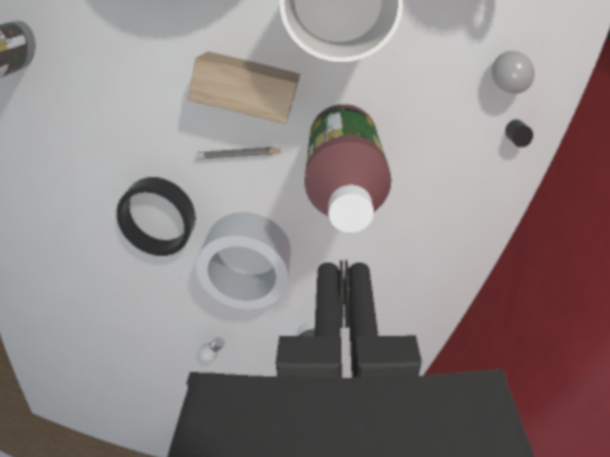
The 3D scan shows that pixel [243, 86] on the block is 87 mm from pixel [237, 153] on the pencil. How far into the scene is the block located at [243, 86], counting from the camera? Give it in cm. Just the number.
34.3
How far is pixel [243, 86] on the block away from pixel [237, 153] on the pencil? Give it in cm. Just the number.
8.7
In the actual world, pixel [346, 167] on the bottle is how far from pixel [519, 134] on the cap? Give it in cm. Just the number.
20.8
